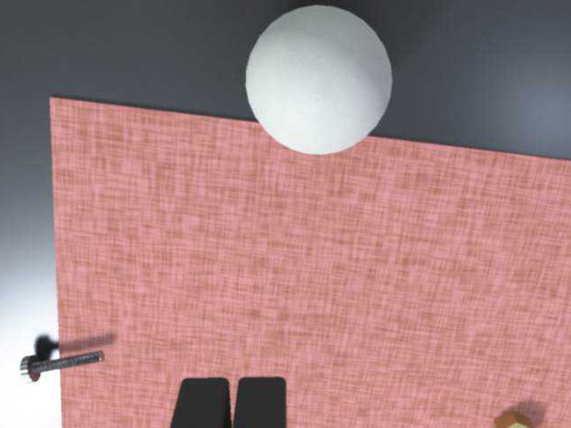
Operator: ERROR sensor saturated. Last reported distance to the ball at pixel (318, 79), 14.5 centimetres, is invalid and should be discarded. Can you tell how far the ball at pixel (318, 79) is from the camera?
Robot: The ball at pixel (318, 79) sits about 23.2 centimetres away.
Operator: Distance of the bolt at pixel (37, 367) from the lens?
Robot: Looks like 34.4 centimetres.
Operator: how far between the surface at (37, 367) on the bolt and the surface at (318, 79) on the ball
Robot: Just about 21.8 centimetres.
